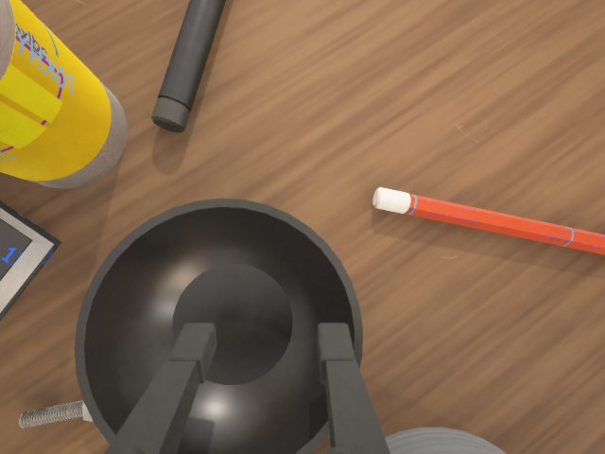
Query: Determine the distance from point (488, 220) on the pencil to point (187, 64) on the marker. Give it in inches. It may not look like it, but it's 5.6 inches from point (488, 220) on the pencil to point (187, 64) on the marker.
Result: 5.6 inches
